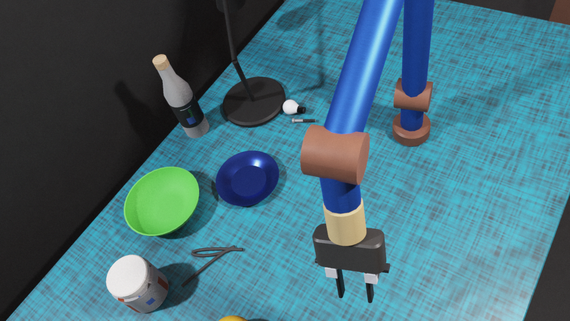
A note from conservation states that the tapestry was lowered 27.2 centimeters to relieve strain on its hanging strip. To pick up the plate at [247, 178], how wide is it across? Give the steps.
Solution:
Distance ~ 99.0 cm
Edge pixels: (217, 193), (276, 163)
Size in the image = sqrt((276 - 217)**2 + (193 - 163)**2) = 66 px
Focal length ~ 450 px
True size = distance * size in the image / focal length = 99.0 * 66 / 450 = 14.5 cm
